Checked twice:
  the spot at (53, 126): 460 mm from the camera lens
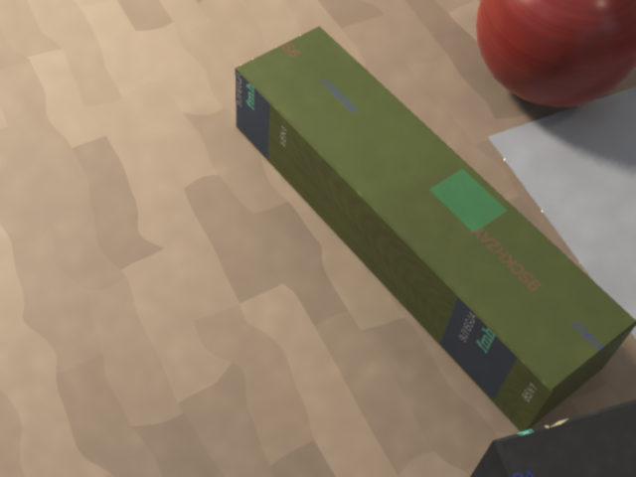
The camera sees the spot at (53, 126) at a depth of 460 mm.
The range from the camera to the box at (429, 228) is 383 mm.
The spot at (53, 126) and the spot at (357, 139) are 166 mm apart.
